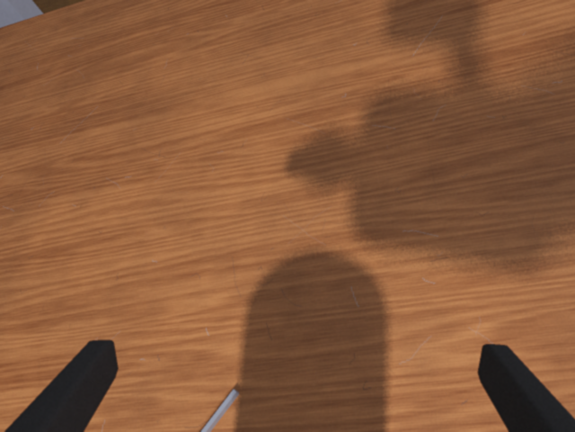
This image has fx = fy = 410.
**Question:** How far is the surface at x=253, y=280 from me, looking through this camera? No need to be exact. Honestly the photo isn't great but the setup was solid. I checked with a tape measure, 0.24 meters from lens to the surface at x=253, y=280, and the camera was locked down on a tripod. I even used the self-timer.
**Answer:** That's given as 0.24 meters.

